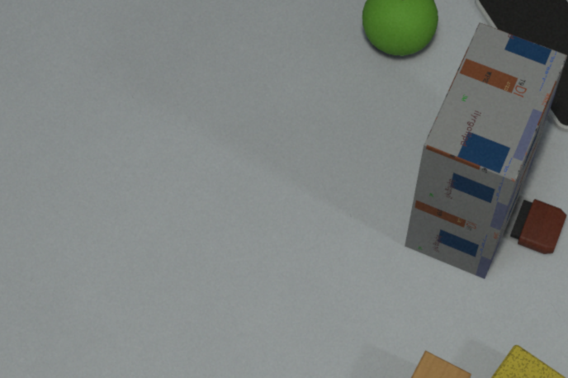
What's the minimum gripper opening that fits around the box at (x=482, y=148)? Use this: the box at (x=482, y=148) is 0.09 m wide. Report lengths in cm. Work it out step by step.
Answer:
Real size ≈ 9.0 cm (from the question)
Answer: 9.0 cm
